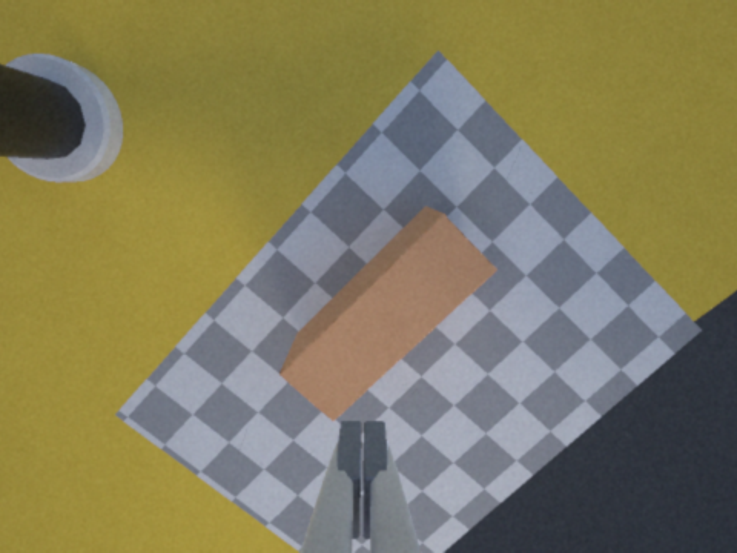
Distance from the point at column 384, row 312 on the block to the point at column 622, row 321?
231 millimetres
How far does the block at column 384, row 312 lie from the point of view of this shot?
277 millimetres
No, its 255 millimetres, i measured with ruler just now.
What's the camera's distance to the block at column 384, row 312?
255 millimetres
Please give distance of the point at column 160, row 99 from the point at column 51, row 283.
168 millimetres
